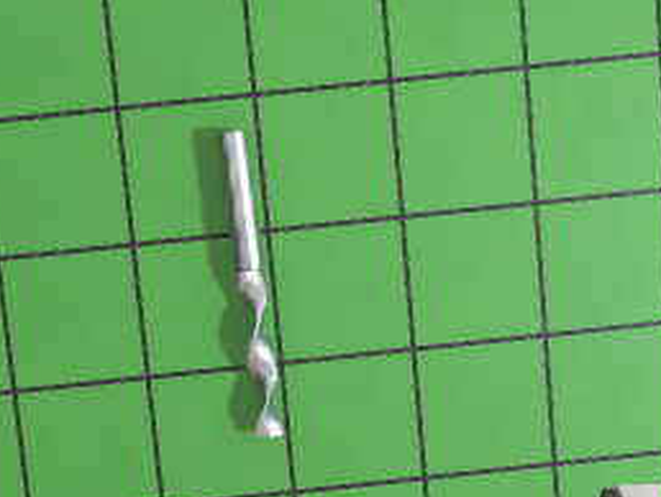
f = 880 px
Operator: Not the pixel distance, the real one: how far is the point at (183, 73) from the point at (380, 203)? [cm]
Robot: Approx. 7.8 cm
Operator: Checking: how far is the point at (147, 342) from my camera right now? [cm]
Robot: Approx. 28.9 cm
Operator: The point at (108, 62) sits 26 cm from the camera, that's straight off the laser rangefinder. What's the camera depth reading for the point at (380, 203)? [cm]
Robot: Approx. 27.4 cm
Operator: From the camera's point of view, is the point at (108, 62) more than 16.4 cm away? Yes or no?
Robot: Yes
